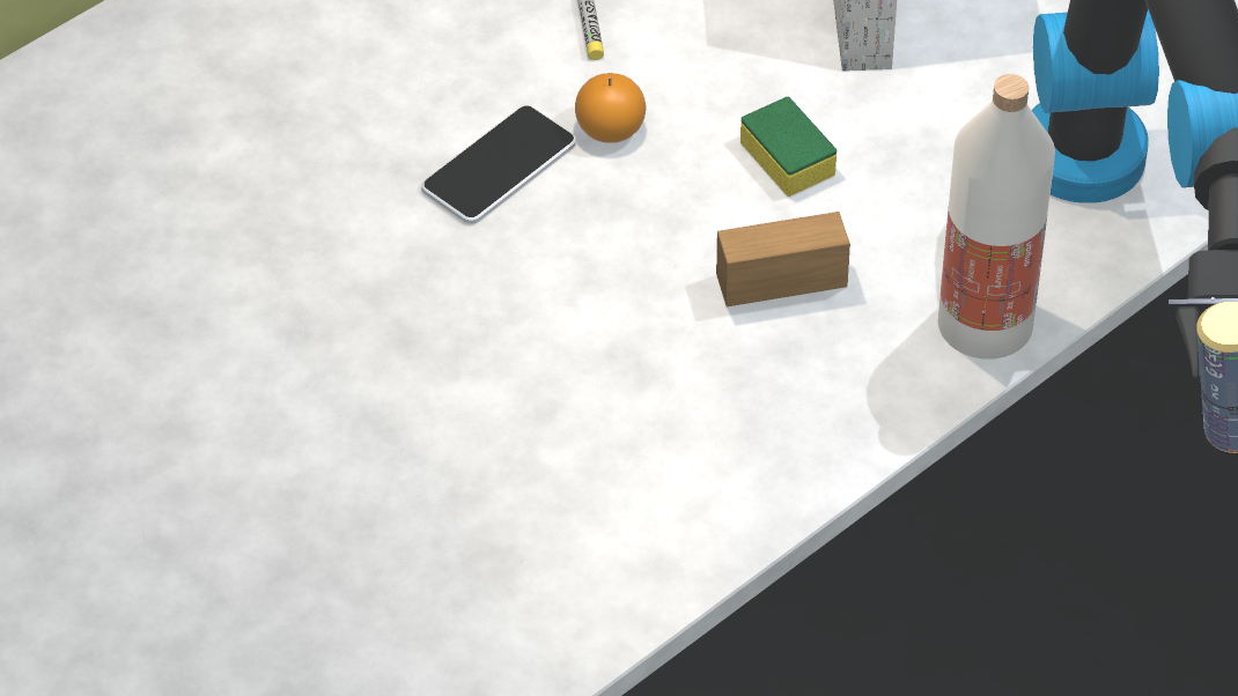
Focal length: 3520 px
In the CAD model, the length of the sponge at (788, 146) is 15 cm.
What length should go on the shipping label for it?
15 cm.

